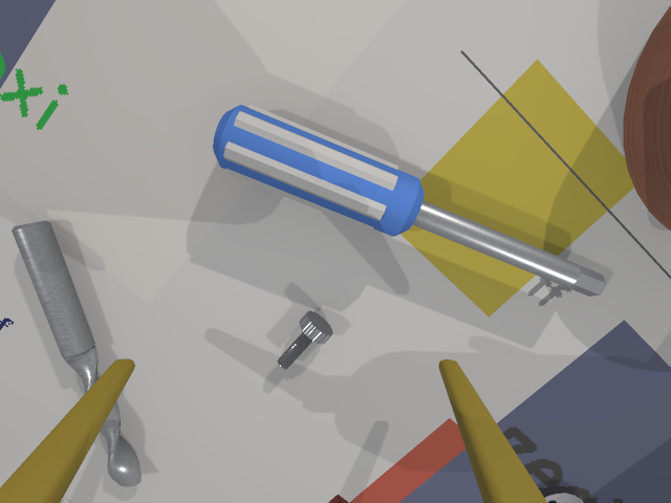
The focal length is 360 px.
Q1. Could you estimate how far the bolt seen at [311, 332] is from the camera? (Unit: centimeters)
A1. 12.3

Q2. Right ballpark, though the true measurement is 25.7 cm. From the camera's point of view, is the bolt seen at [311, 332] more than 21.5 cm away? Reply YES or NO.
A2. YES

